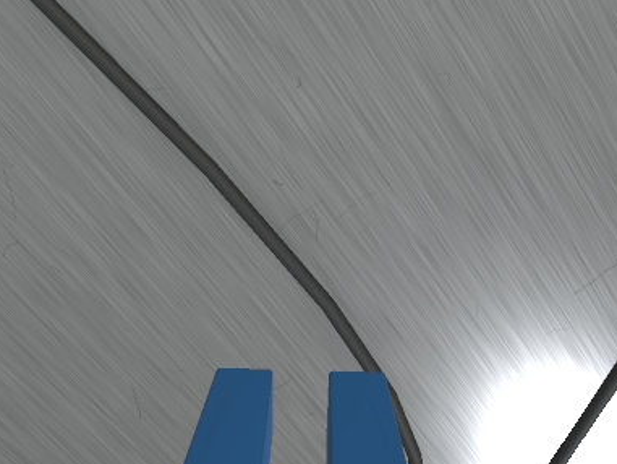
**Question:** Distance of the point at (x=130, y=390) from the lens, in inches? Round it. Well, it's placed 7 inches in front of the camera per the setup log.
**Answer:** 7 inches

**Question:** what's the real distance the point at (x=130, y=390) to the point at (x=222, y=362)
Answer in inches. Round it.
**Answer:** 1 inch

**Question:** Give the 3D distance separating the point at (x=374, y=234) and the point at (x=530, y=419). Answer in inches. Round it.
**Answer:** 3 inches

